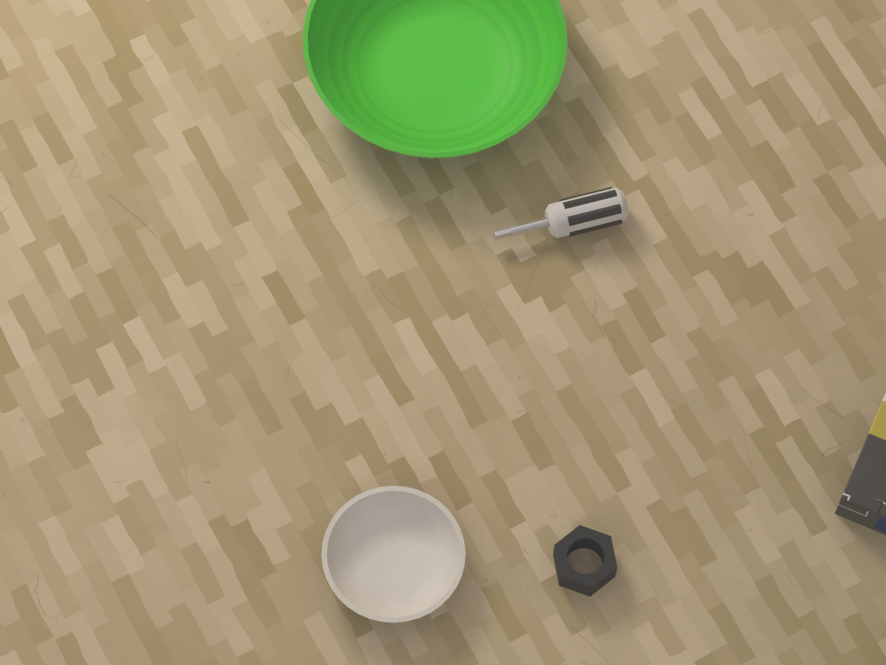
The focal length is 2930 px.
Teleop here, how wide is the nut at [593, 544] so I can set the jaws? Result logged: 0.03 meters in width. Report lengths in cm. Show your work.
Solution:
True size = 3.0 cm (your figure)
So the width is 3.0 cm.
